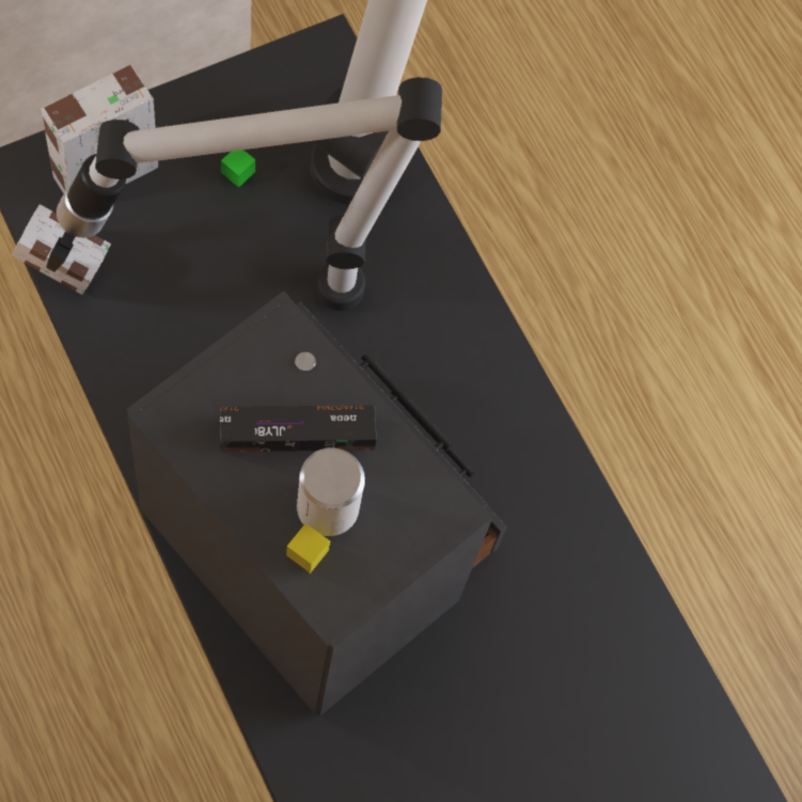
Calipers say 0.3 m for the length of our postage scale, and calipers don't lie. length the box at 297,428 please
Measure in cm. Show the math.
Distance from the camera: about 222.4 cm
Endpoints: (220, 429), (375, 427)
Apparent size = sqrt((375 - 220)^2 + (429 - 427)^2) = 155 px
Focal length: about 1860 px
Real size = distance from the camera * apparent size / focal length = 222.4 * 155 / 1860 = 18.5 cm
